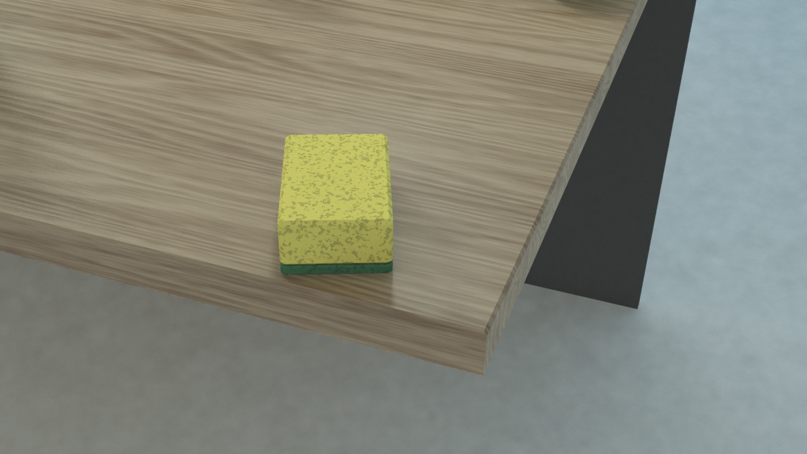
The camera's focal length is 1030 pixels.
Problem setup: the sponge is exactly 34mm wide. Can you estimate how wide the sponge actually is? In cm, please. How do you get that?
Real size = 3.4 cm (as stated)
So the width is 3.4 cm.
